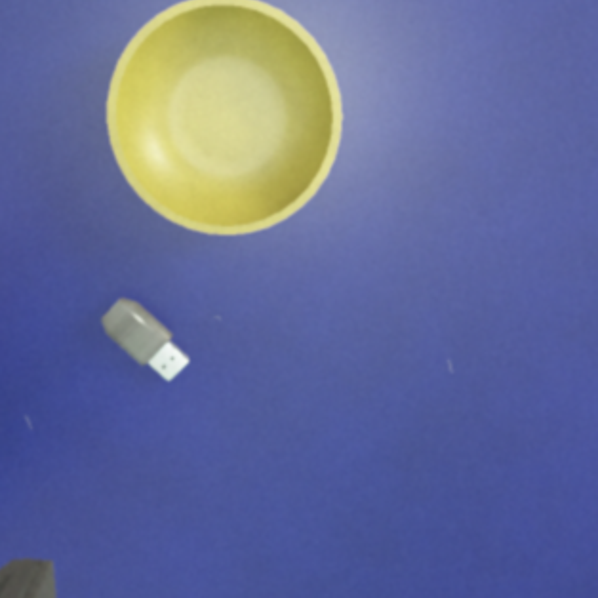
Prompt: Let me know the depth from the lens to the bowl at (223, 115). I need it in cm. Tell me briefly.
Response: Roughly 28.9 centimeters from the viewpoint.

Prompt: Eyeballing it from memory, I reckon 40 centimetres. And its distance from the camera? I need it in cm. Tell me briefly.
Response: Maybe 28.9 centimeters.

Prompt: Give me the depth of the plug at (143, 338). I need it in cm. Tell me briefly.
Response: It's 31.1 centimeters away.

